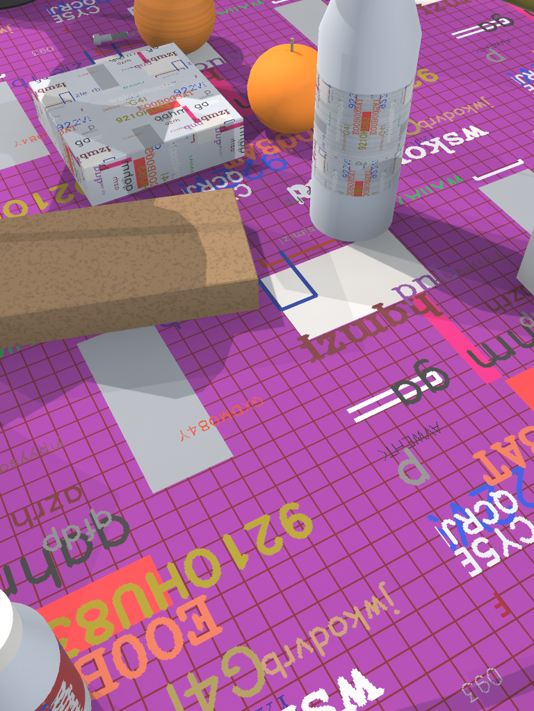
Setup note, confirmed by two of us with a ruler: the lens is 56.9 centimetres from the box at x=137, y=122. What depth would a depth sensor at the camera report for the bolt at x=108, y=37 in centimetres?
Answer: 70.4
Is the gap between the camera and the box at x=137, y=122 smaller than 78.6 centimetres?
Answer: yes
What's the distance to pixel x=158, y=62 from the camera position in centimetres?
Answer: 62.2
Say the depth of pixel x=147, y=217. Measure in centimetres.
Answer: 51.1
